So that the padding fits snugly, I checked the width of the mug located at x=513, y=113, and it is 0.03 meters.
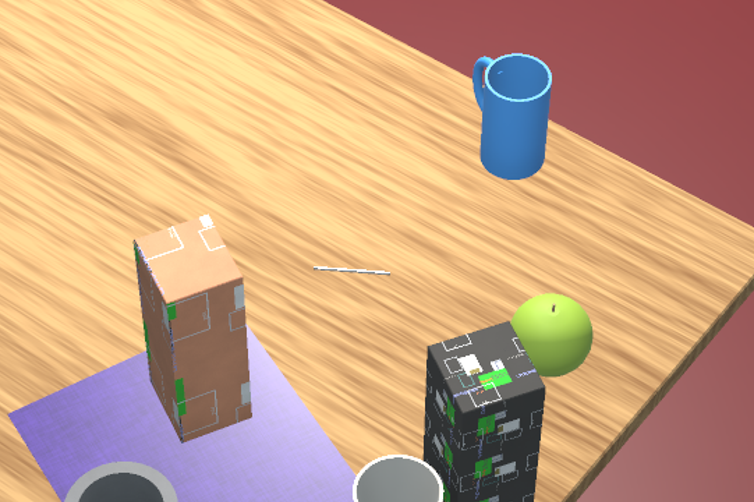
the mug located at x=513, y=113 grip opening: 0.03 meters
